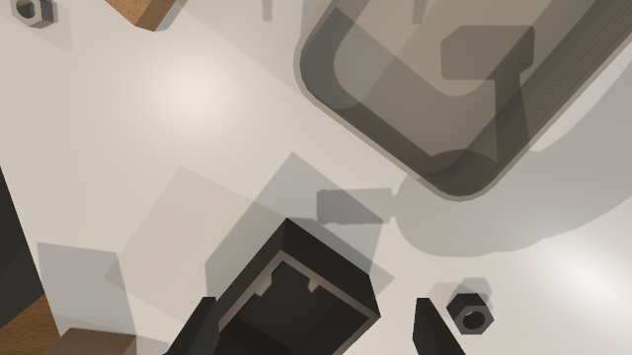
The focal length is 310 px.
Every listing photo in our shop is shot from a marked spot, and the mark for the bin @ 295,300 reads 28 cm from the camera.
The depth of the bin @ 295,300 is 28 cm.
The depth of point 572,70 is 19 cm.
